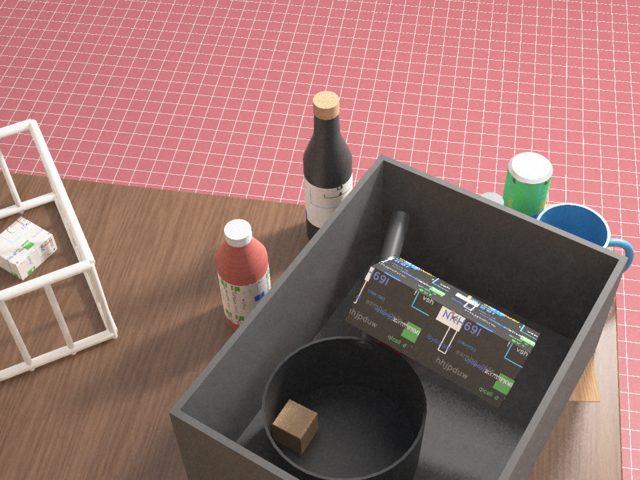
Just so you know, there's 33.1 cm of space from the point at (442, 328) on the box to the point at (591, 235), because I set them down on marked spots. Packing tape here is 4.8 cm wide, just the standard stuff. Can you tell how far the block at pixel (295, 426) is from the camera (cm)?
106.2 cm
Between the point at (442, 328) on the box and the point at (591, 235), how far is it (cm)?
33.1 cm
